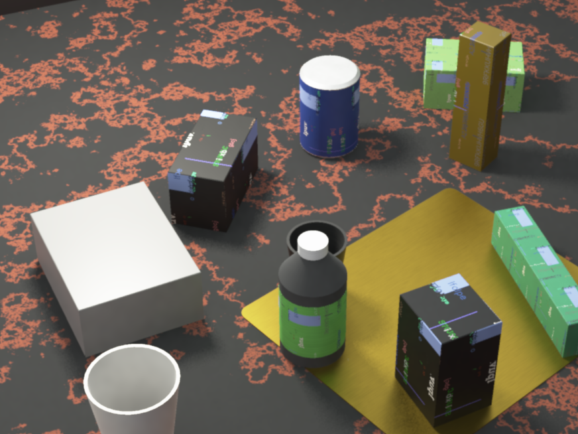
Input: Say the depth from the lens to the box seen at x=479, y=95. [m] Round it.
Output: 1.5 m.
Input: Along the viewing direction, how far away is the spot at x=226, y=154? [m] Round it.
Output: 1.5 m.
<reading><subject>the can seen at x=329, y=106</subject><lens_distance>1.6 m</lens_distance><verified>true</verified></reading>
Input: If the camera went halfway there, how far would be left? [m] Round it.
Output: 0.8 m.
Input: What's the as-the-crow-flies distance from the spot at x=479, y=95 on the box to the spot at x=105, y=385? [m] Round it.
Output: 0.6 m.
